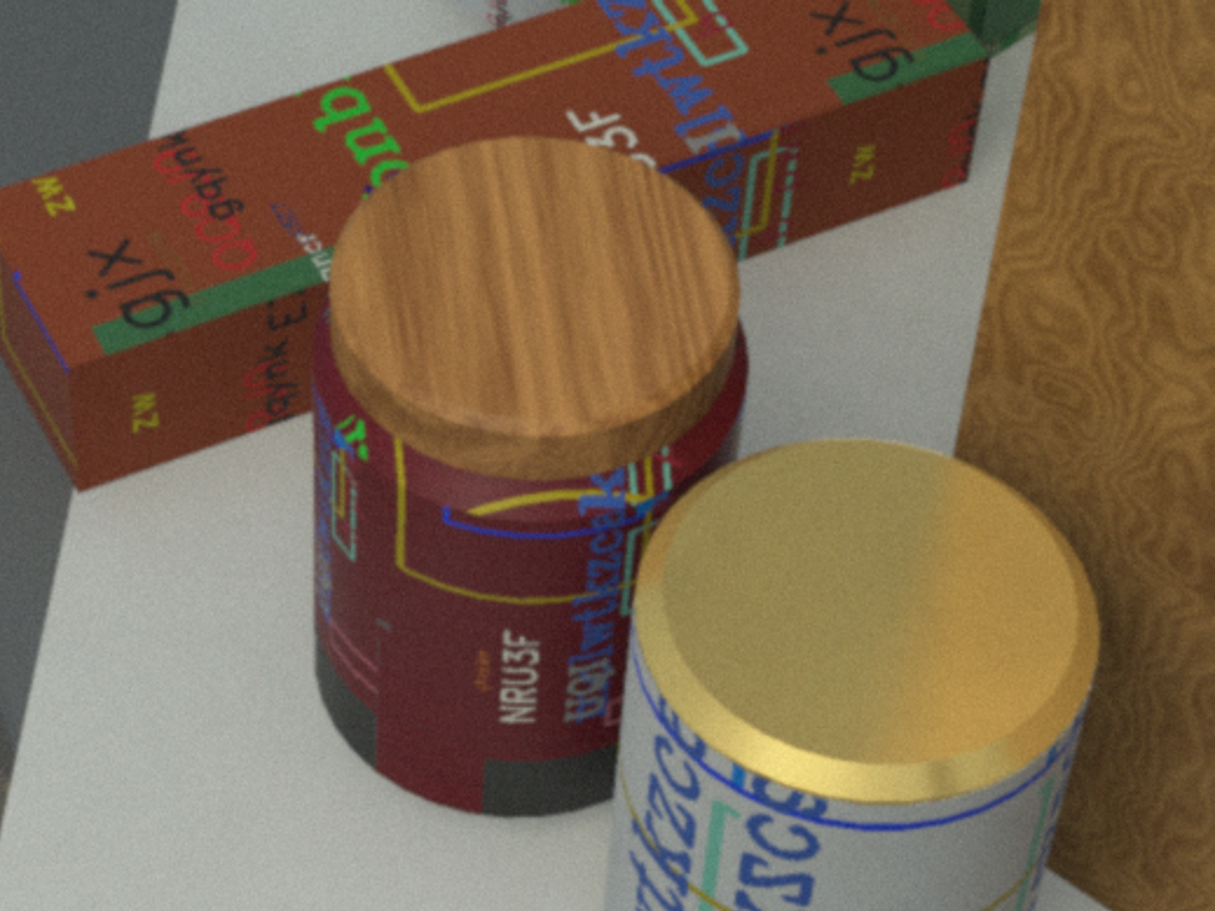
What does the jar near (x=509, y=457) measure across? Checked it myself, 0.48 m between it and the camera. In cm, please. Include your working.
Distance = 48.0 cm (from the question)
Edge pixels: (314, 477), (703, 477)
Span in pixels = 703 - 314 = 389 px
Focal length ≈ 3730 px
Actual span = distance · span in pixels / focal length = 48.0 · 389 / 3730 = 5.0 cm
